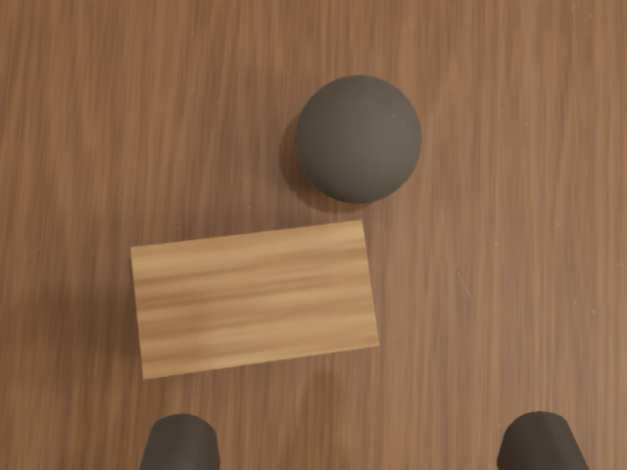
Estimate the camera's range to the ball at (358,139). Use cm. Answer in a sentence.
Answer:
It's 22.3 cm away.
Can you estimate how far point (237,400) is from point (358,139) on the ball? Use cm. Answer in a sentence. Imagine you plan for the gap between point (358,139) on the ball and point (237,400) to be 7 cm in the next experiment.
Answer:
My estimate is 13.4 cm.
